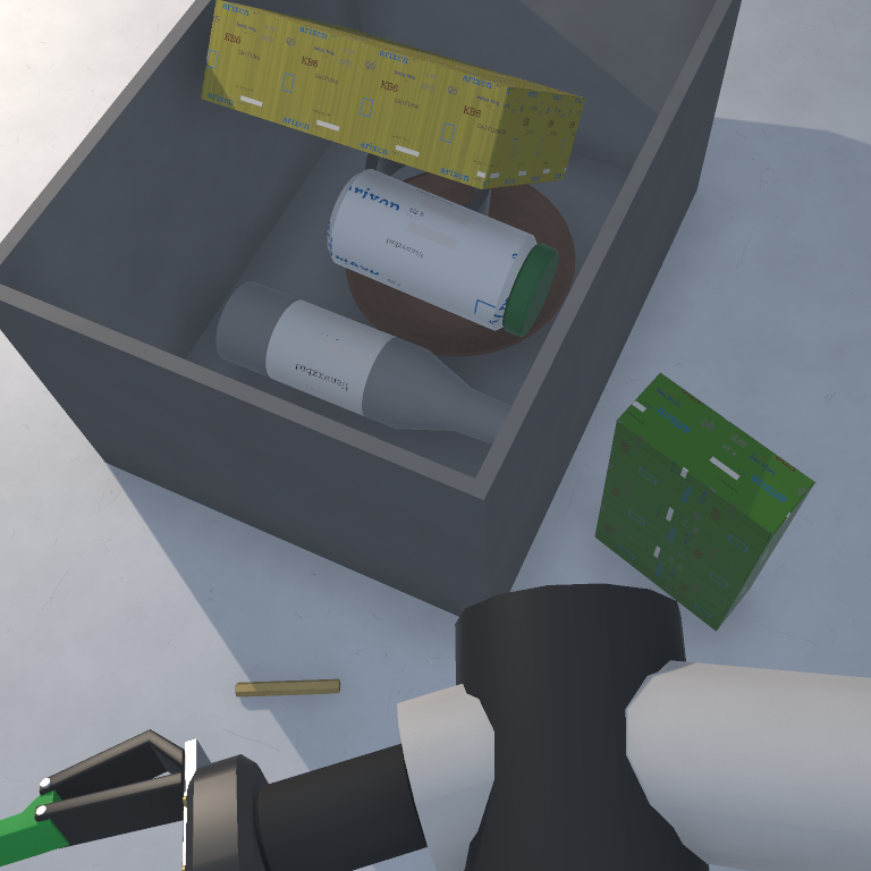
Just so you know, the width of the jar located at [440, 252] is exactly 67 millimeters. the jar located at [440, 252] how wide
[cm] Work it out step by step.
True span ~ 6.7 cm (as stated)
There's nothing to calculate: the width is 6.7 cm.
